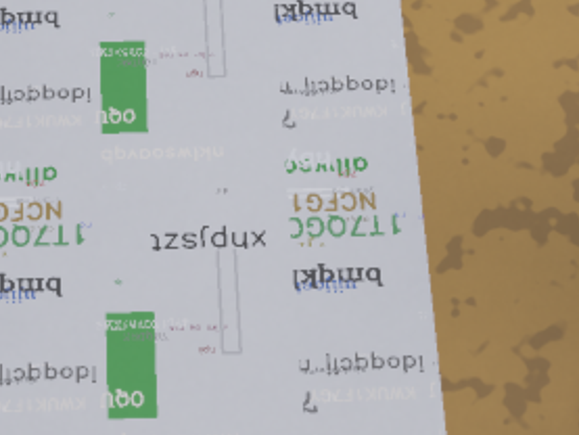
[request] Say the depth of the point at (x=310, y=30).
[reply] 372 millimeters
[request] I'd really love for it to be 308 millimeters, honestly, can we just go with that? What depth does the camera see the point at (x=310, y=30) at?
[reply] 372 millimeters
